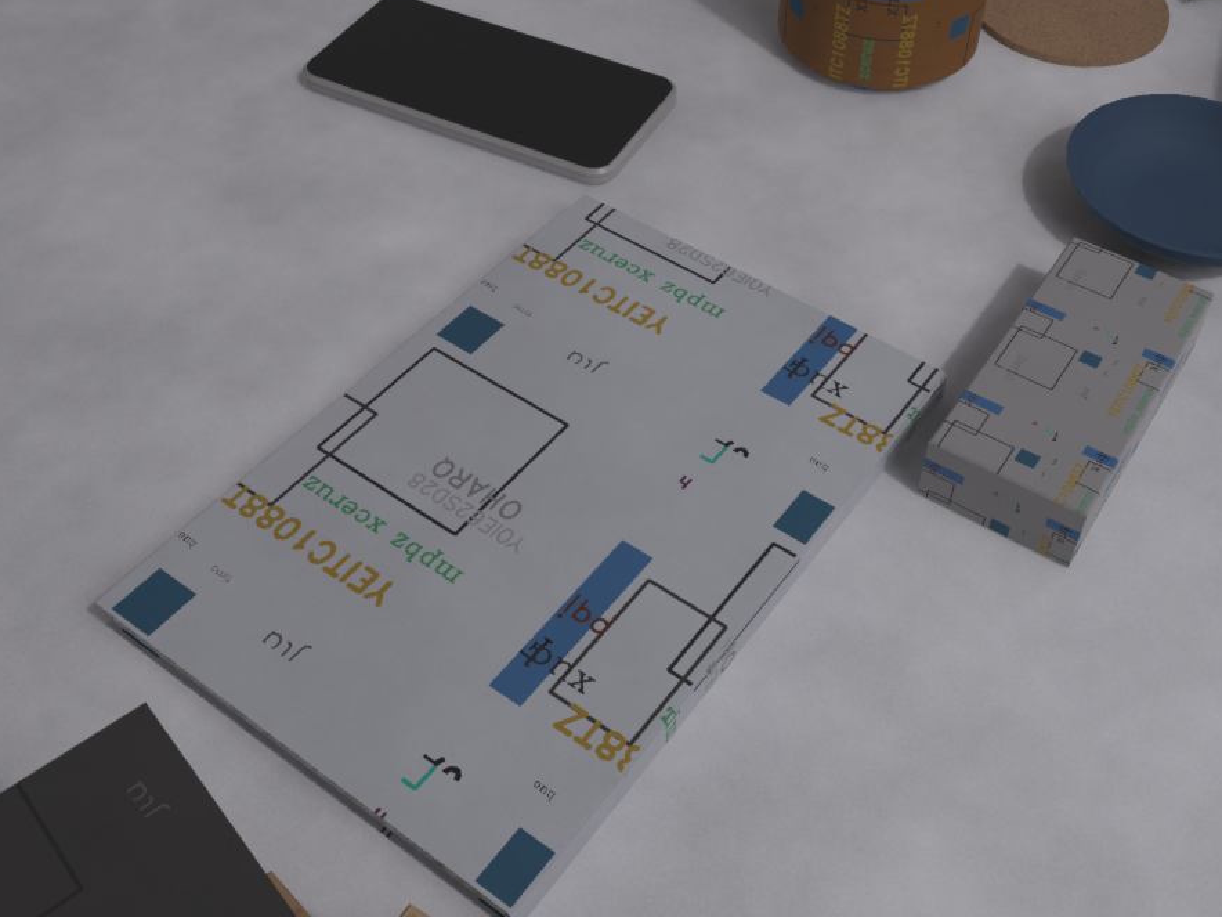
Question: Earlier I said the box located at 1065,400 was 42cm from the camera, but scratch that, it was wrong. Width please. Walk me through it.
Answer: Depth ≈ 46.3 cm
Edge pixels: (992, 352), (1141, 437)
Size in pixels = √((1141 − 992)² + (437 − 352)²) = 172 px
Focal length ≈ 1440 px
Actual size = depth × size in pixels ÷ focal length = 46.3 × 172 ÷ 1440 = 5.5 cm
